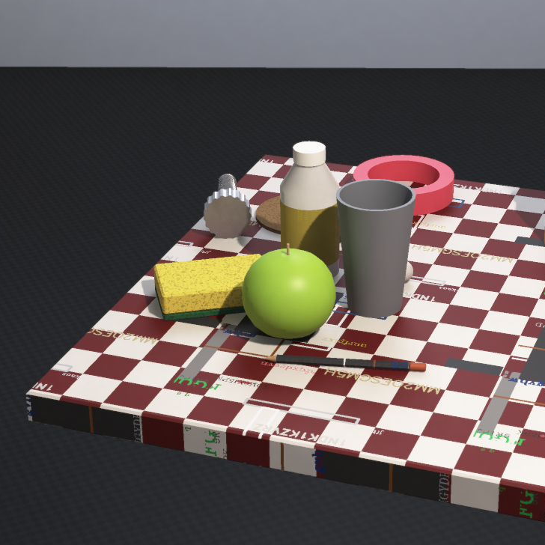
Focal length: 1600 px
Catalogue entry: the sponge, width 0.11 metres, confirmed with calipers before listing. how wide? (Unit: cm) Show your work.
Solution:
True size ≈ 11.0 cm (from the question)
Answer: 11.0 cm
